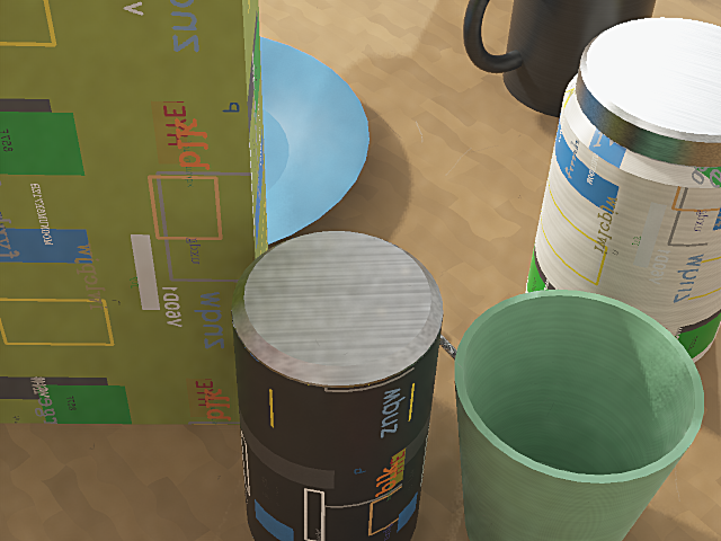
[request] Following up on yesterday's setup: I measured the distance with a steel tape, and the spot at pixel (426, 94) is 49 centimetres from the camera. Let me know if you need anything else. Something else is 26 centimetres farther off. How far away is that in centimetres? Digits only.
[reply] 75
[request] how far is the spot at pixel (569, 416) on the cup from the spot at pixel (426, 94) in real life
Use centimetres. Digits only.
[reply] 20.4
